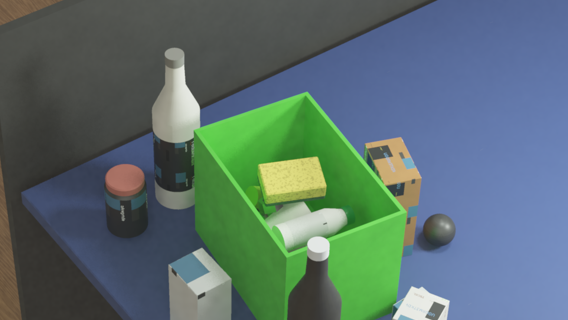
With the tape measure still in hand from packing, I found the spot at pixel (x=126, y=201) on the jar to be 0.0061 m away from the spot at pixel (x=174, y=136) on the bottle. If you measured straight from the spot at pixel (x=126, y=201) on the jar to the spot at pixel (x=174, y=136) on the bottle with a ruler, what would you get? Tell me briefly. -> I think there's been a mix-up: it looks like 0.13 m, not 0.0061 m.
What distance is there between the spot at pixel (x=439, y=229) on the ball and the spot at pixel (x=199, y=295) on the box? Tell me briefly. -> About 0.44 m.
